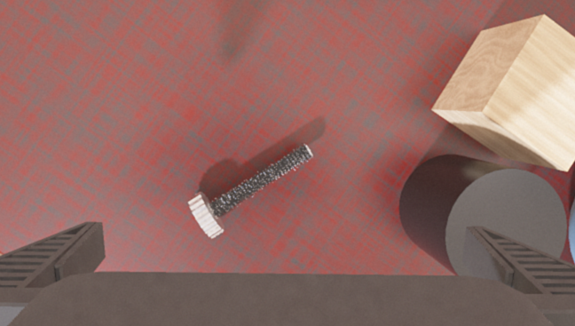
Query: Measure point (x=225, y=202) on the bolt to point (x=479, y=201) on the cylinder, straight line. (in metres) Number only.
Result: 0.097
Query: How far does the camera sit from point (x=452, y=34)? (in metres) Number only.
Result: 0.207
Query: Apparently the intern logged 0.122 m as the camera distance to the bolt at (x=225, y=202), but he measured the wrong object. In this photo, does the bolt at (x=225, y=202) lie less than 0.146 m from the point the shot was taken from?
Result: no
